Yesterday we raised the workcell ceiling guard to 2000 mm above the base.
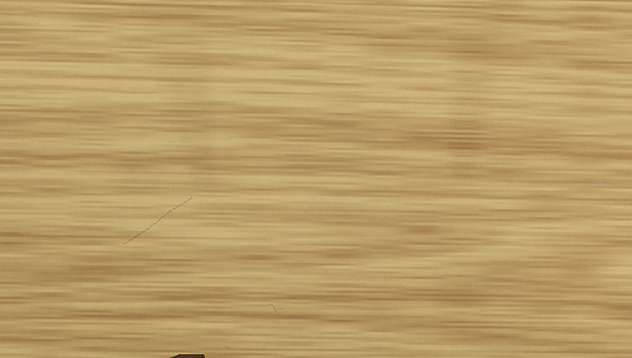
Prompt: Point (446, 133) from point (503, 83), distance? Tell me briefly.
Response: They're about 27 mm apart.

